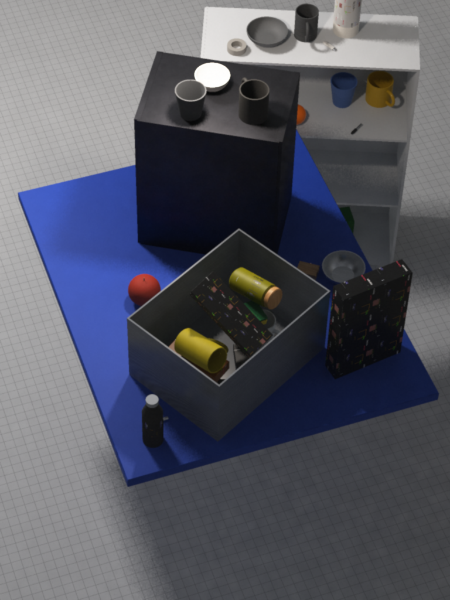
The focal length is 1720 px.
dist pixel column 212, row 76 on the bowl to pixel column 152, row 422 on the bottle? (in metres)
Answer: 0.9 metres.
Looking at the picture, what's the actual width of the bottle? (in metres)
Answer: 0.05 metres.
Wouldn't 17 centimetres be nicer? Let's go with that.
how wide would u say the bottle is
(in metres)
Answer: 0.05 metres.
